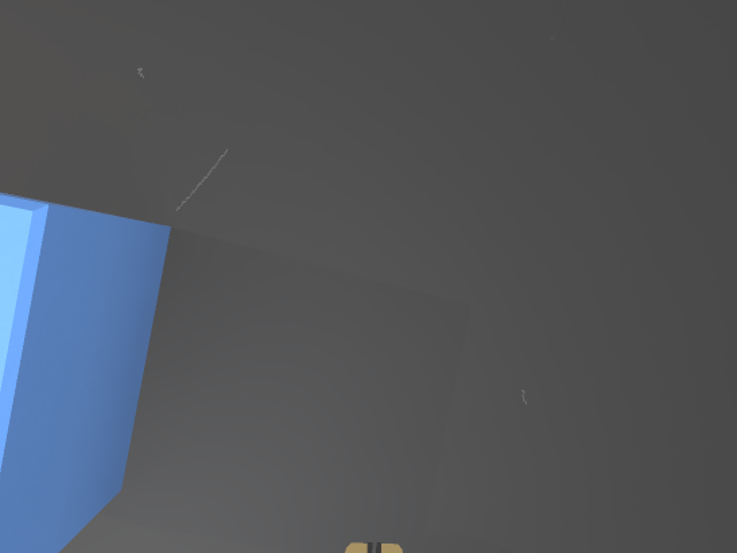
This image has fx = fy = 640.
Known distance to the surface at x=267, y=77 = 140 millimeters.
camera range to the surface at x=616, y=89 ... 142 millimeters.
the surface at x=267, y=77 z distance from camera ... 140 millimeters.
